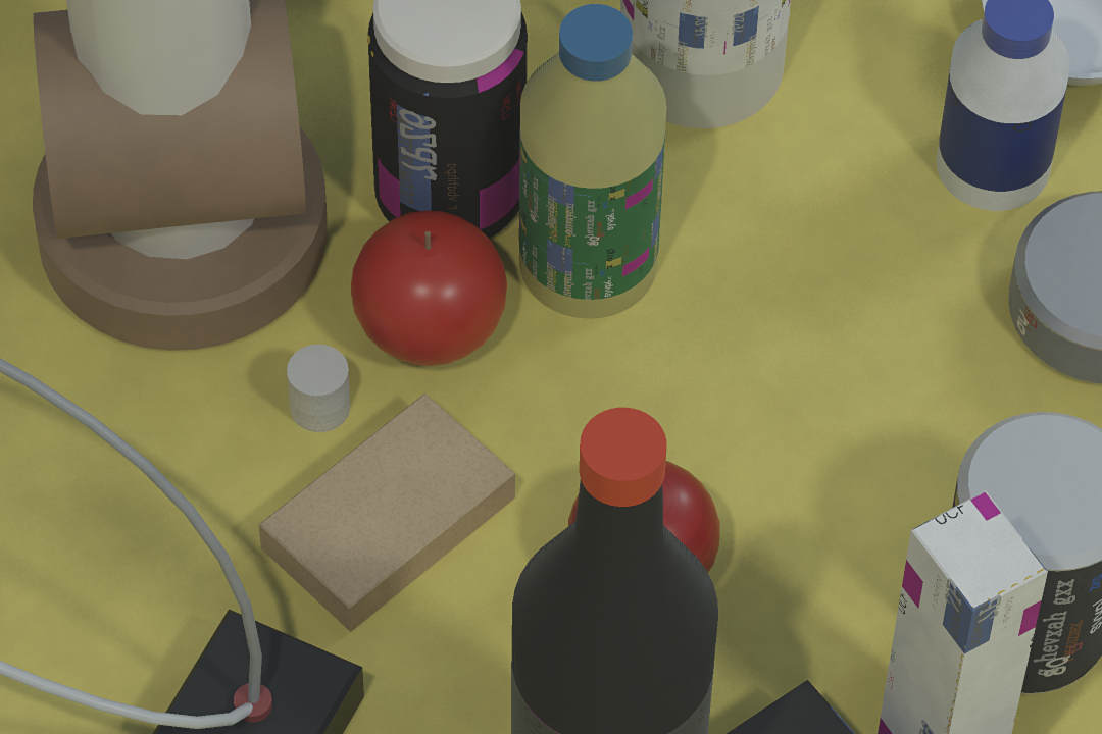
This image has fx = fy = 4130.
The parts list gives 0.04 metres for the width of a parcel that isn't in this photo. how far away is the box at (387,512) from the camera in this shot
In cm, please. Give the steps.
Physical size ≈ 5.9 cm
Edge pixels: (344, 457), (432, 564)
Size in pixels = √((432 - 344)² + (564 - 457)²) = 139 px
Depth = focal length · physical size / size in pixels = 4130 · 5.9 / 139 = 175.3 cm
